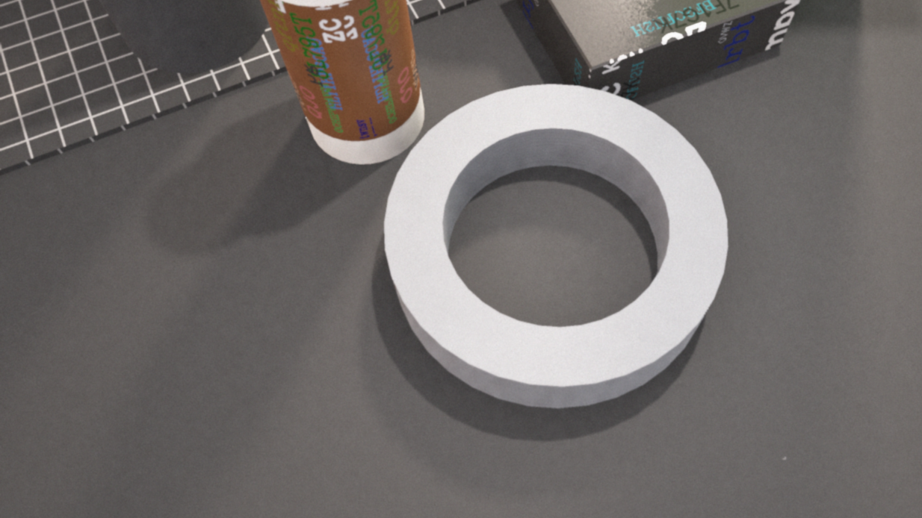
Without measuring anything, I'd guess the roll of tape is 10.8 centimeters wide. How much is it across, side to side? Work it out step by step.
Distance from the camera: about 26.3 cm
Edge pixels: (394, 285), (722, 203)
Span in pixels = sqrt((722 - 394)^2 + (285 - 203)^2) = 338 px
Focal length: about 800 px
Actual span = distance from the camera * span in pixels / focal length = 26.3 * 338 / 800 = 11.1 cm
